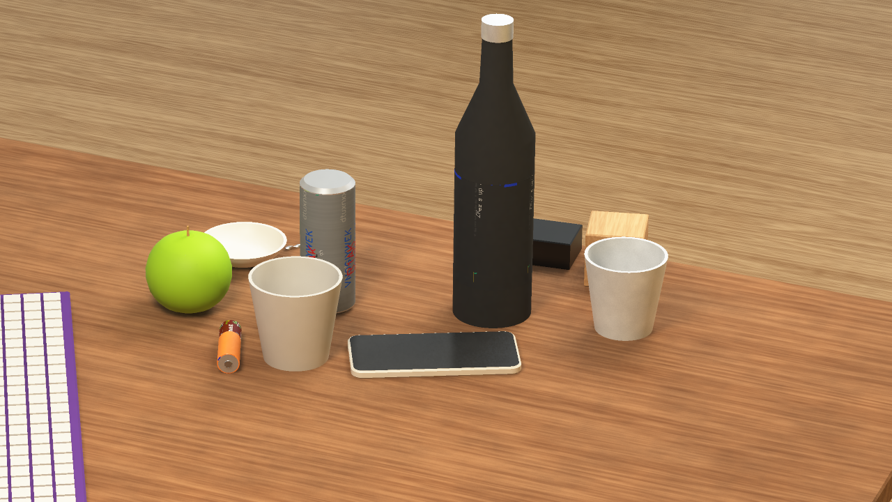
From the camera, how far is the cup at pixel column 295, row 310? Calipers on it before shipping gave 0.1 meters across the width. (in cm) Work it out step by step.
Real size ≈ 10.0 cm (from the question)
Edges: (255, 314), (335, 314)
Apparent size = 335 - 255 = 80 px
Focal length ≈ 3490 px
Depth = focal length * real size / apparent size = 3490 * 10.0 / 80 = 436.2 cm
